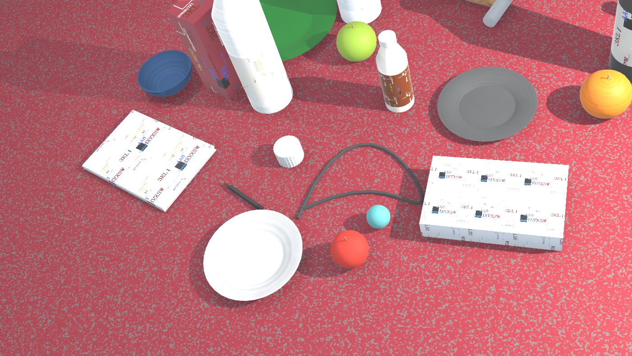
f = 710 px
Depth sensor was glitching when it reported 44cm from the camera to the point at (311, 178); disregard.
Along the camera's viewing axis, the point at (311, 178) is 128.8cm out.
